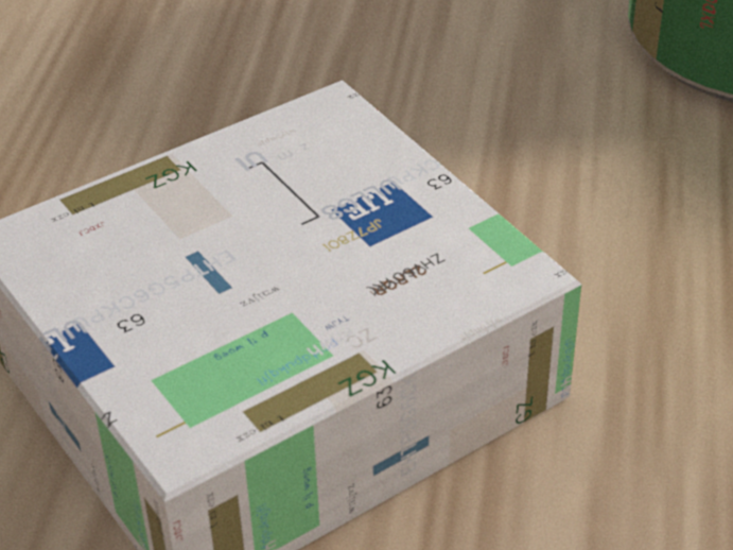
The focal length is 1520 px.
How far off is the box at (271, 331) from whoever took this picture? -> 25.6 cm
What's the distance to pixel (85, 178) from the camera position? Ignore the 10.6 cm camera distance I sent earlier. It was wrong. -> 33.5 cm
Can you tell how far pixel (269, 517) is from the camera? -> 24.9 cm
